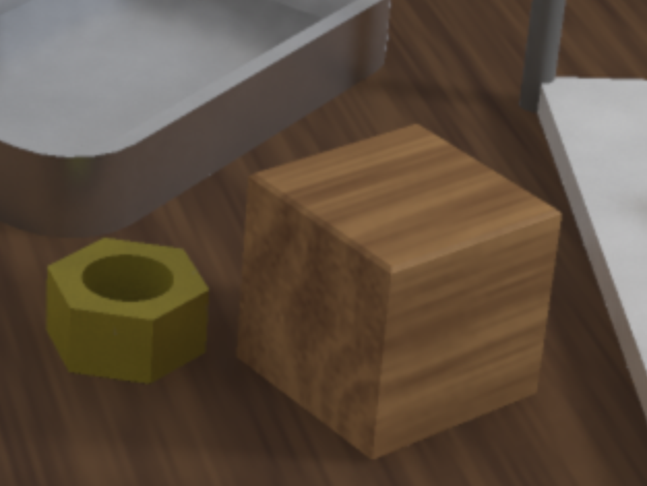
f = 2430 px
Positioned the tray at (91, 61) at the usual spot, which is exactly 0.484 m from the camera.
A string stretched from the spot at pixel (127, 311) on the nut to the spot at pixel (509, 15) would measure 0.167 m.
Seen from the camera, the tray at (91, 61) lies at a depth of 0.484 m.
